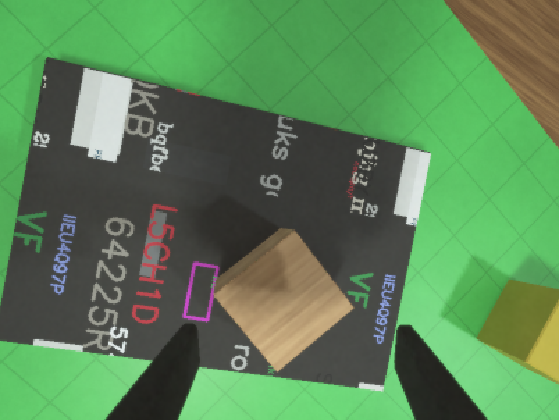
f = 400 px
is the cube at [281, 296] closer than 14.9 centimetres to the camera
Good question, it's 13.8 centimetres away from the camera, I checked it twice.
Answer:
Yep.
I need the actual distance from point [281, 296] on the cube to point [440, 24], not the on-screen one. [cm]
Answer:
15.9
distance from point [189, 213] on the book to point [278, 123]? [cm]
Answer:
5.5
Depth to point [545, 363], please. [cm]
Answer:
16.6
